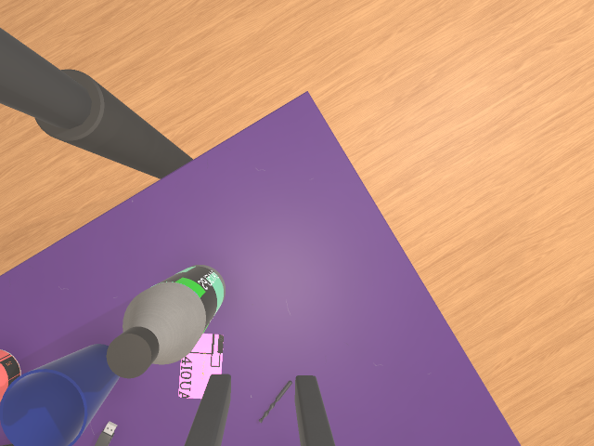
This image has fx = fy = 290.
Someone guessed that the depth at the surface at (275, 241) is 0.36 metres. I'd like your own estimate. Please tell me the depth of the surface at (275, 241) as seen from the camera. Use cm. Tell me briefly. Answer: Looks like 37.9 cm.
